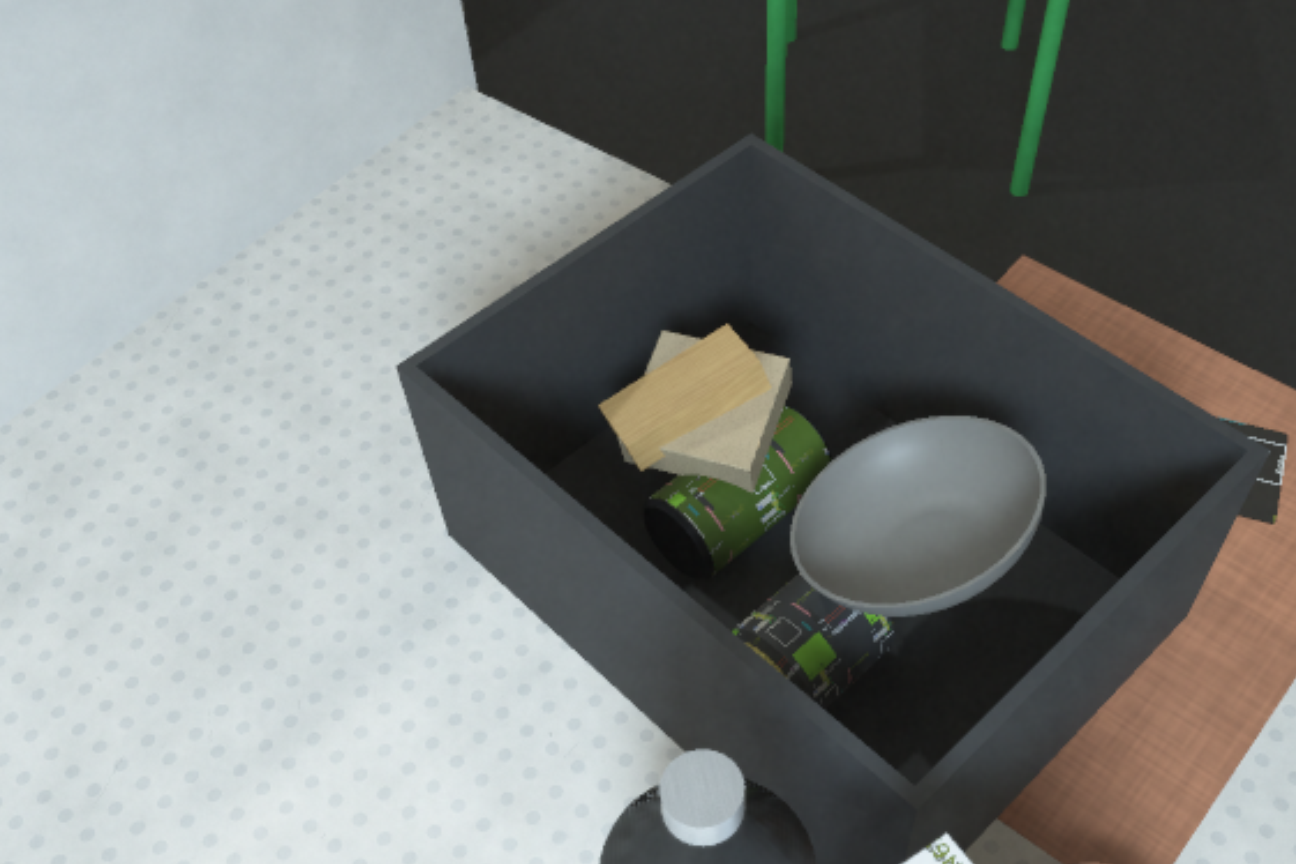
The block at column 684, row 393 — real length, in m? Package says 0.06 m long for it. 0.06
